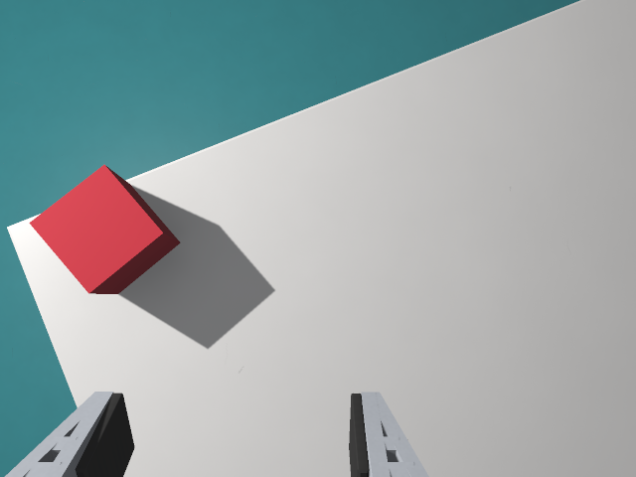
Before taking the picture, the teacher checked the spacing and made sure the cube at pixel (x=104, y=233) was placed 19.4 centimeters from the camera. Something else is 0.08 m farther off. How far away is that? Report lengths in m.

0.274 m.

